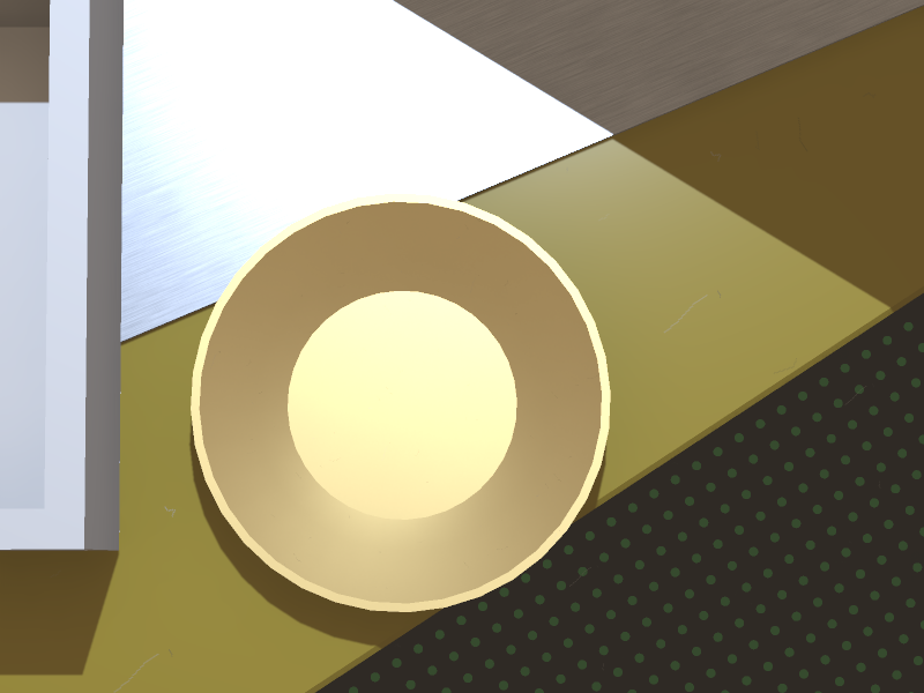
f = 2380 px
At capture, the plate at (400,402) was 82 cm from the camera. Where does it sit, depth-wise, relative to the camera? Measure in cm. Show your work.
Distance ≈ 82.0 cm (given)
There's nothing to calculate: the depth is 82.0 cm.
